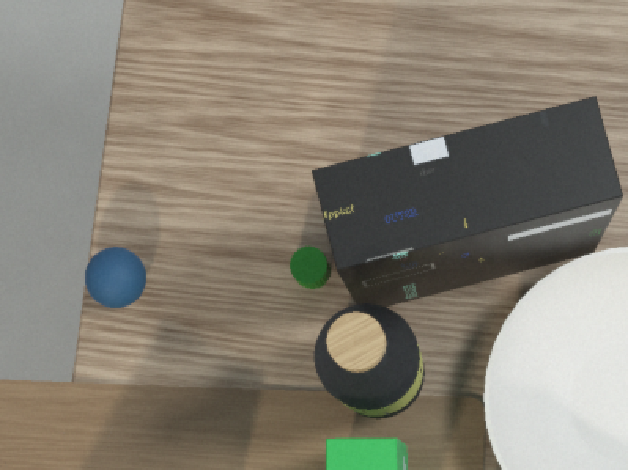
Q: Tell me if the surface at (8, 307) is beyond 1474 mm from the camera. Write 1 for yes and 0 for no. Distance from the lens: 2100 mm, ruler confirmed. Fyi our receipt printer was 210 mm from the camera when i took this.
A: 1
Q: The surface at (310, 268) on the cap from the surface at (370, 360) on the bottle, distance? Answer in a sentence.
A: It comes to 225 mm.
